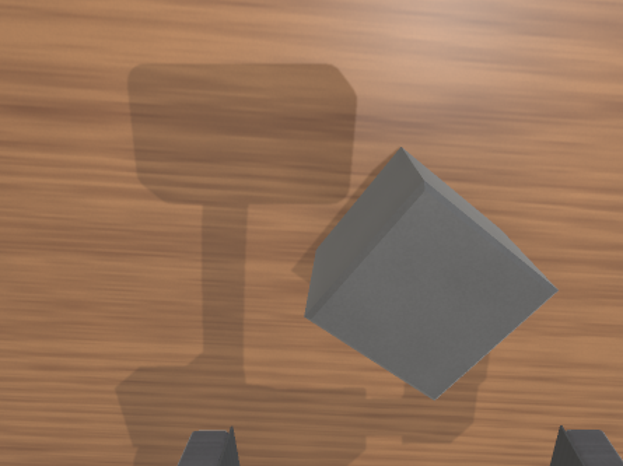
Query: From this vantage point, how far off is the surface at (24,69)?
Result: 5.5 inches
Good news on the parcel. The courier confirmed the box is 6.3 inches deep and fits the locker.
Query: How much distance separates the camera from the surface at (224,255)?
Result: 6.2 inches
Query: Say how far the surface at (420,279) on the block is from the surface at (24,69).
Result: 5.4 inches
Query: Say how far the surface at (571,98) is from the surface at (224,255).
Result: 5.1 inches
